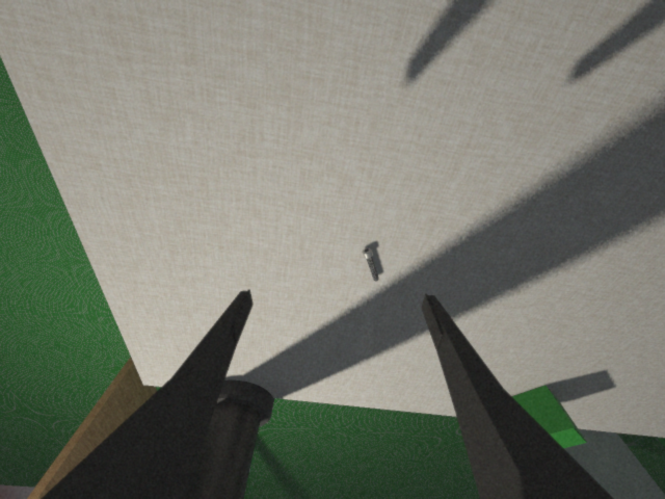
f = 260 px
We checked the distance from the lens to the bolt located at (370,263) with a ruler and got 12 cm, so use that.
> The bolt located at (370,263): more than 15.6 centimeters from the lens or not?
No.
